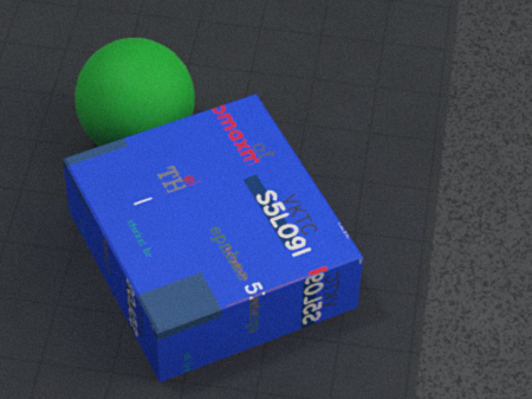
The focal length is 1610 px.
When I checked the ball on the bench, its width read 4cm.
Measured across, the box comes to 8cm.
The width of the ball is 4cm.
